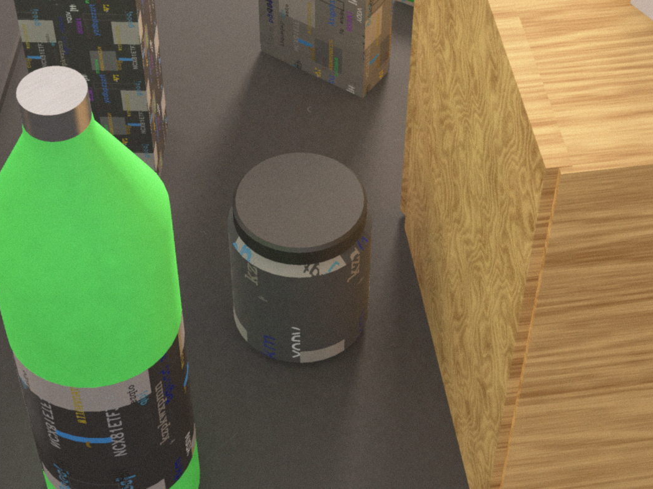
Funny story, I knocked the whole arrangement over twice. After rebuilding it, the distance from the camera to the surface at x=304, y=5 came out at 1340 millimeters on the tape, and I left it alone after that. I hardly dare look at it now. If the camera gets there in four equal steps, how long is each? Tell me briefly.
That comes to 335 millimeters.
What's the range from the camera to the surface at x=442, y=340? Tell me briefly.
1153 millimeters from the camera.
